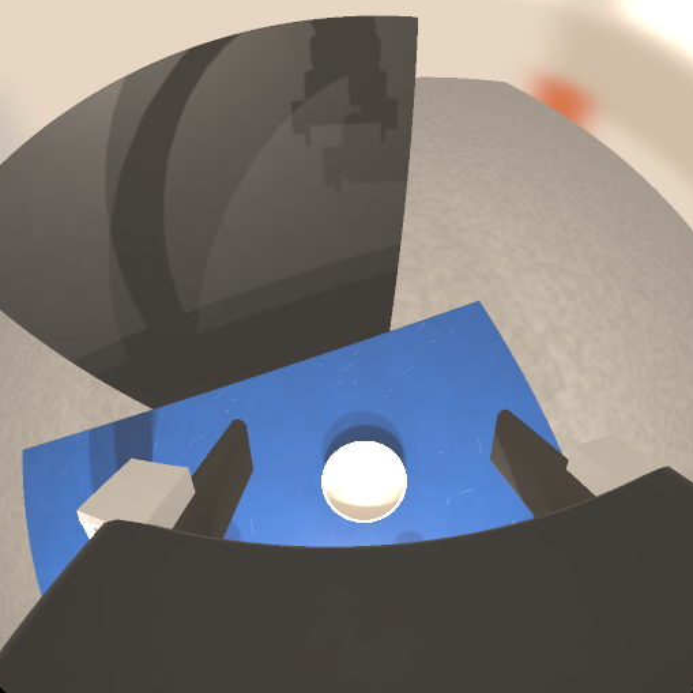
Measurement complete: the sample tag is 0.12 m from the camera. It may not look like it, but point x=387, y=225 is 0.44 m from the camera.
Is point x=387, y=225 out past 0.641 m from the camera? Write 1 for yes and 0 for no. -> 0
